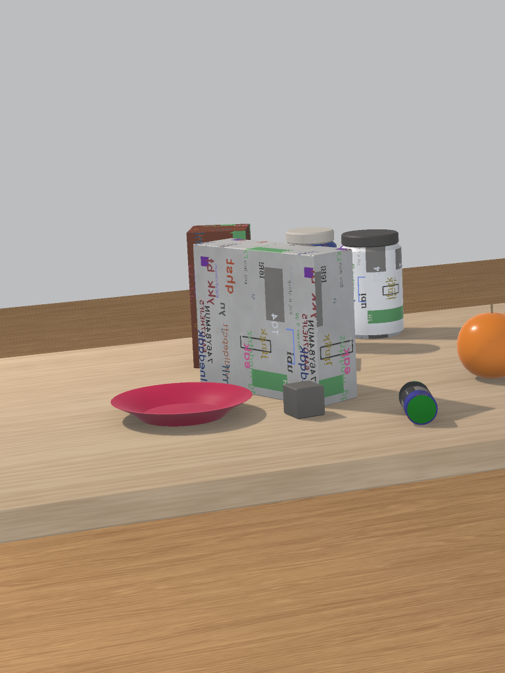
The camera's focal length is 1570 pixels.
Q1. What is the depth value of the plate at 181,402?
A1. about 174 centimetres

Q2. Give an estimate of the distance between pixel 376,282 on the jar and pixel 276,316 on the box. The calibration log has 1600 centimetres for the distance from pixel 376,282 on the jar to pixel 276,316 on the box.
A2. Roughly 35 centimetres. The 1600 centimetres figure must have the wrong number or unit.

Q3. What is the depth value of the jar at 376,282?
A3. about 205 centimetres

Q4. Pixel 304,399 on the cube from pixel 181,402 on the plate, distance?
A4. about 16 centimetres

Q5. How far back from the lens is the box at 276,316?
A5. about 173 centimetres

